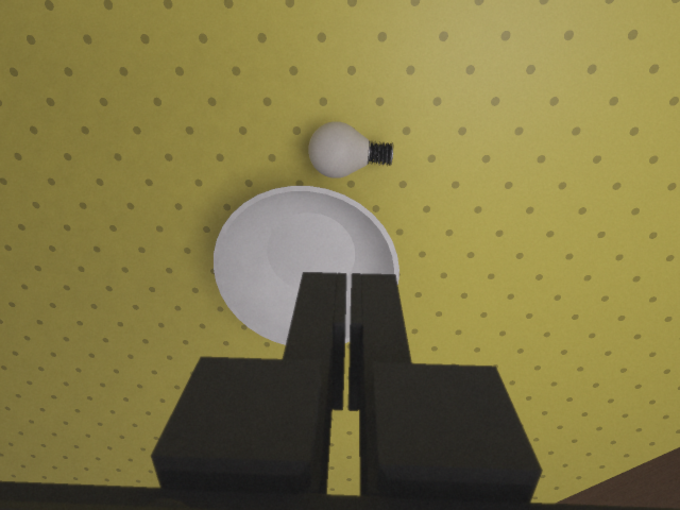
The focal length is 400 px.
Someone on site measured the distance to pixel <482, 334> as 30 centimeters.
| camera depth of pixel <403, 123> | 23.4 centimeters |
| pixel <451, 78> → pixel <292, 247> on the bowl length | 14 centimeters |
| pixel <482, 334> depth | 30 centimeters |
